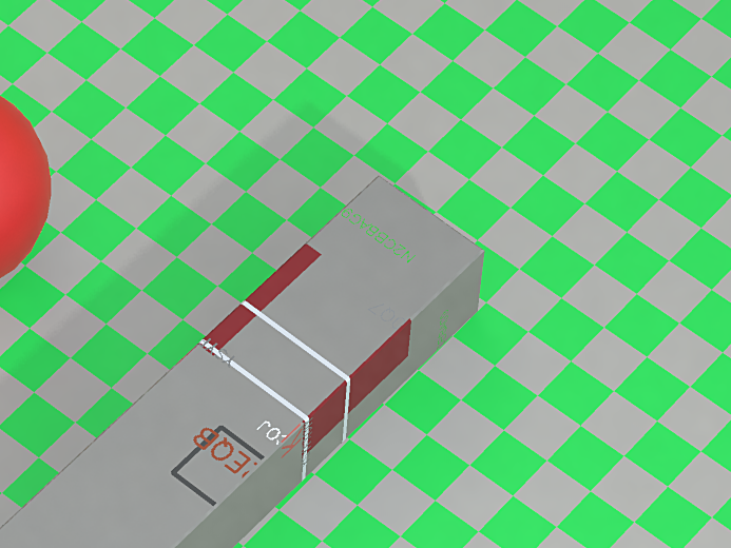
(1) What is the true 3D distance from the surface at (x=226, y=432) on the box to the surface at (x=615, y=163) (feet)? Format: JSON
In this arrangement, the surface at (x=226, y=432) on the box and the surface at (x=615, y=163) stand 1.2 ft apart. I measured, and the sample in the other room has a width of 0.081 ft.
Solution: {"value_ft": 1.2}
